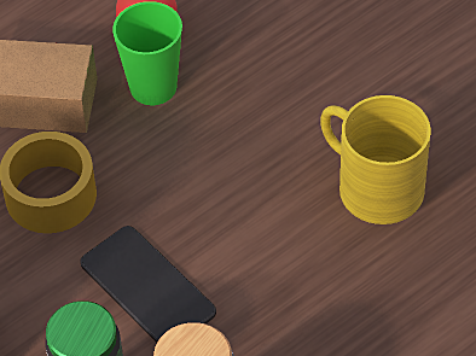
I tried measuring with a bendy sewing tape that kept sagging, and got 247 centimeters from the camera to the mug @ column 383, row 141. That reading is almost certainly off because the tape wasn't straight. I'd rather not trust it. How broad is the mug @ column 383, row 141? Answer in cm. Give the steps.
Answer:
Depth: about 179.9 cm
Opposite edges: (340, 169), (427, 150)
Size in pixels = sqrt((427 - 340)^2 + (169 - 150)^2) = 89 px
Focal length: about 1830 px
Actual size = depth * size in pixels / focal length = 179.9 * 89 / 1830 = 8.7 cm
